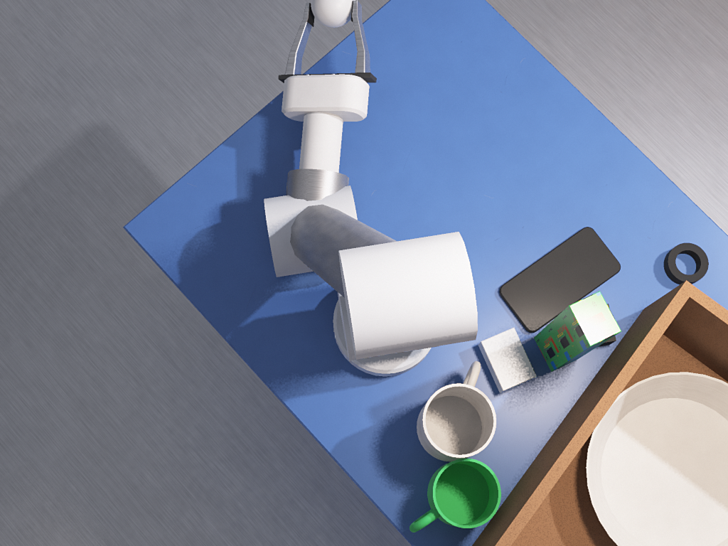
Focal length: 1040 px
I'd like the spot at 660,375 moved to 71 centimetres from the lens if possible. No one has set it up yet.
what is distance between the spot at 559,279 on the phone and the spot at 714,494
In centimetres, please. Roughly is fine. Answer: 32 centimetres
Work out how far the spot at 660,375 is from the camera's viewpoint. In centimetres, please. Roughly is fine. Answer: 125 centimetres
